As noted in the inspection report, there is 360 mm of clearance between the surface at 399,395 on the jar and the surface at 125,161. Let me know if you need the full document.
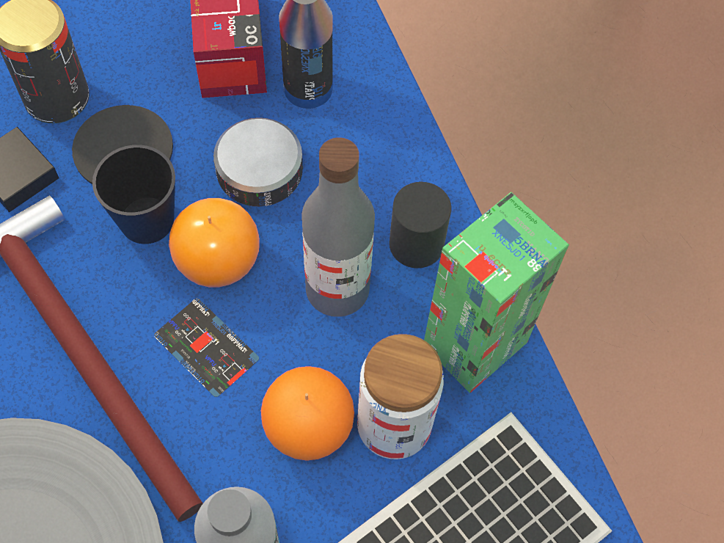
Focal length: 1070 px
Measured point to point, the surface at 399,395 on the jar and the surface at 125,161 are 360 mm apart.
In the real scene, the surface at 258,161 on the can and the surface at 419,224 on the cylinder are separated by 176 mm, point to point.
